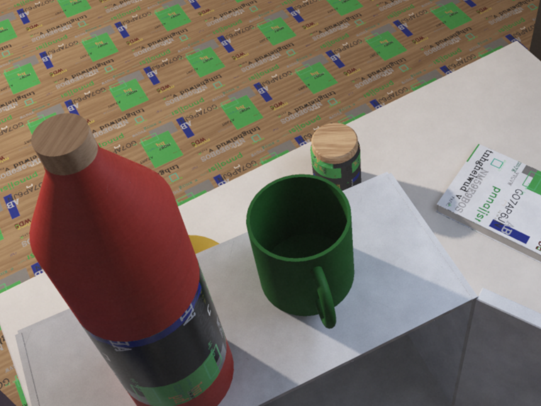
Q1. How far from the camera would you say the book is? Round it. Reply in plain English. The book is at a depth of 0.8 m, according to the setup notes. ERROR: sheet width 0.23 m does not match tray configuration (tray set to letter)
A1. Relative to the camera, the book sits at a depth of 0.8 m.

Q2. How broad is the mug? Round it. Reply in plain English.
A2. The width of the mug is 0.07 m.

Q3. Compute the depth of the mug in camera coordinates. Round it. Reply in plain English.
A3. In camera coordinates, the mug has a depth of 0.56 m.

